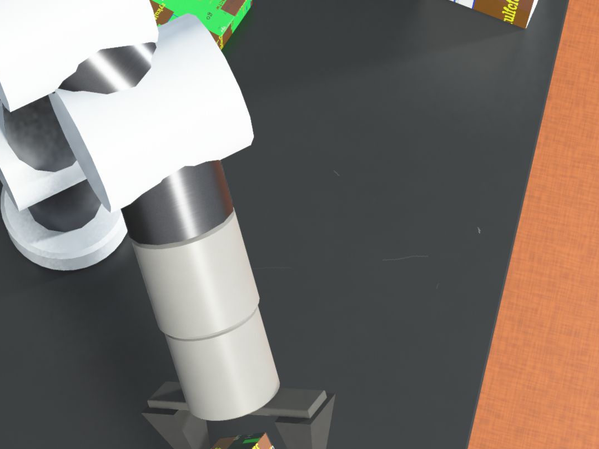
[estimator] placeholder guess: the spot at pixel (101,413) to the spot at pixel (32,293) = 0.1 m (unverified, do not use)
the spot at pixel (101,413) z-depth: 1.37 m
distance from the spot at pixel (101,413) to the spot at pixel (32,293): 0.13 m
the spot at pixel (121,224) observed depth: 1.4 m
